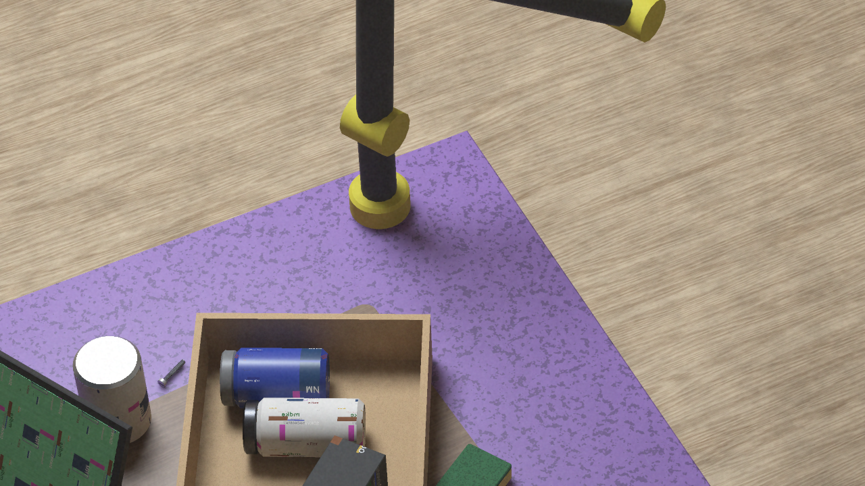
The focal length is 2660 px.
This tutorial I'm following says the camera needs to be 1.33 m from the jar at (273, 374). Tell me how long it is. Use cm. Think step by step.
Distance from the camera: about 290.6 cm
Endpoints: (219, 378), (329, 378)
Size in the image = 329 - 219 = 110 px
True size = distance from the camera * size in the image / focal length = 290.6 * 110 / 2660 = 12.0 cm
